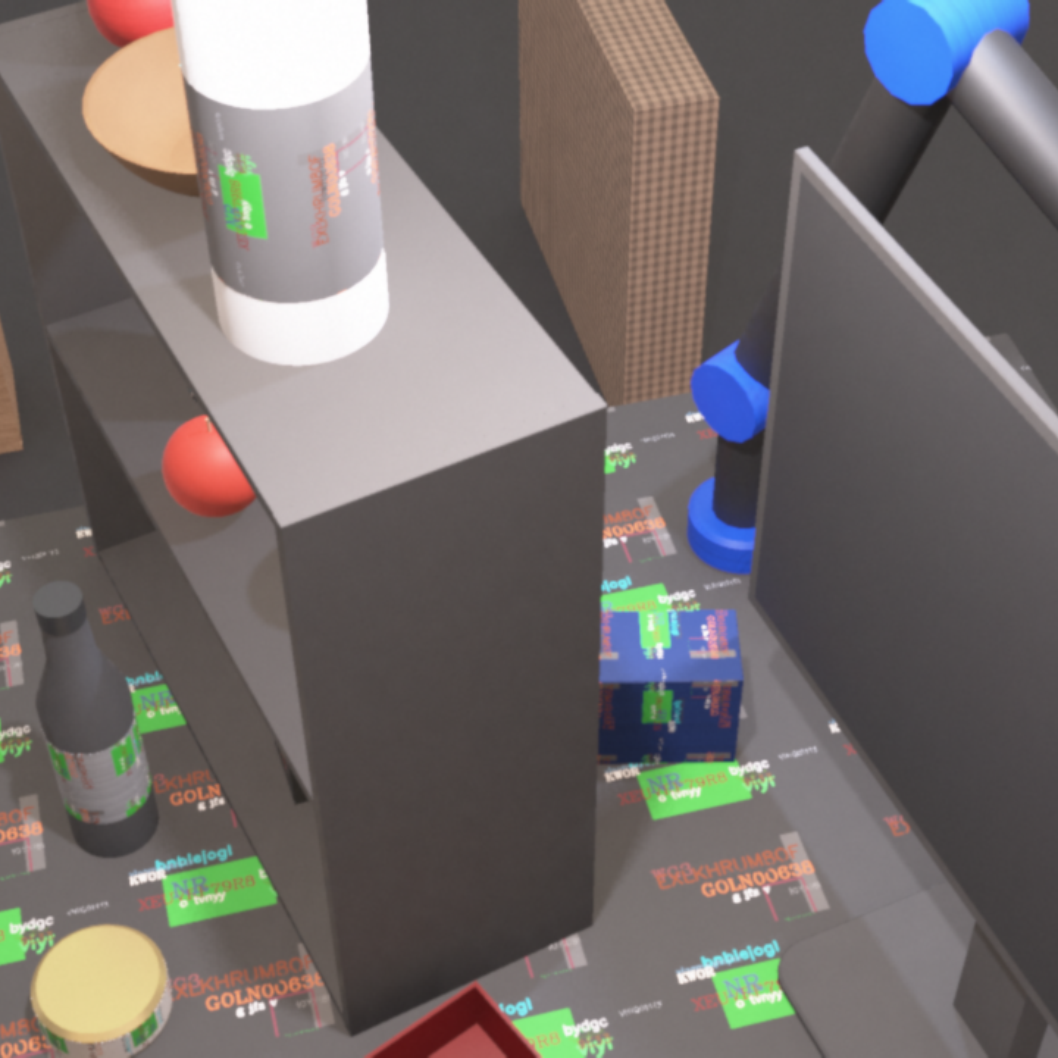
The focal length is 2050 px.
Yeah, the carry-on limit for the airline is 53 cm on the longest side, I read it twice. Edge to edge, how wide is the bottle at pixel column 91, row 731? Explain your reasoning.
Depth ≈ 130.1 cm
Opposite edges: (43, 730), (133, 707)
Size in the image = sqrt((133 - 43)^2 + (730 - 707)^2) = 93 px
Actual size = depth * size in the image / focal length = 130.1 * 93 / 2050 = 5.9 cm
